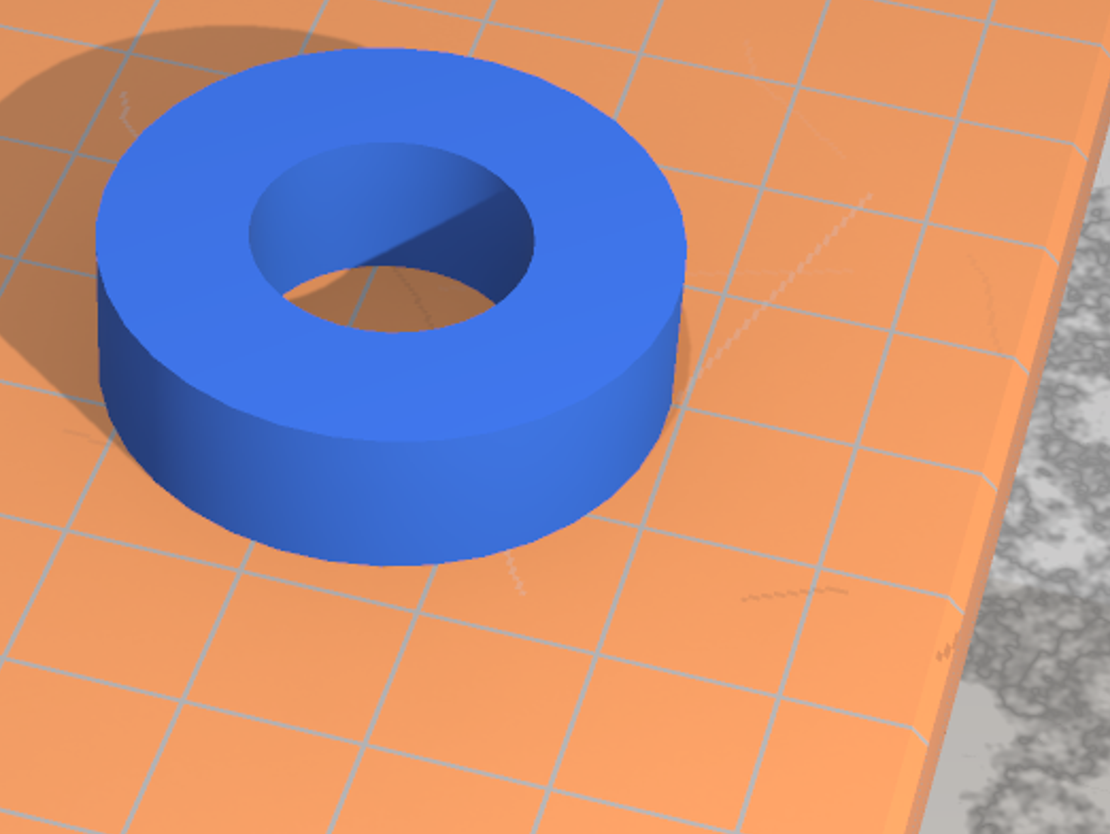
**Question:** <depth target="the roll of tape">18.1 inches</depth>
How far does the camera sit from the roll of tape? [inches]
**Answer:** 18.1 inches

